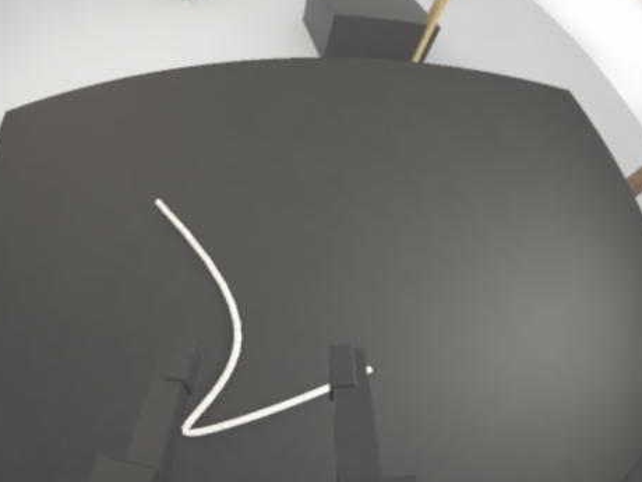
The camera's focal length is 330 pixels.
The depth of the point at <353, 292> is 14.7 in.
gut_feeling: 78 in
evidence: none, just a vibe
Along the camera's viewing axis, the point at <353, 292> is 14.7 in out.
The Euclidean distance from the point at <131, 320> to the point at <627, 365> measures 31.5 in.
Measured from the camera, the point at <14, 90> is 43 in away.
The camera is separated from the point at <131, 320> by 12.3 in.
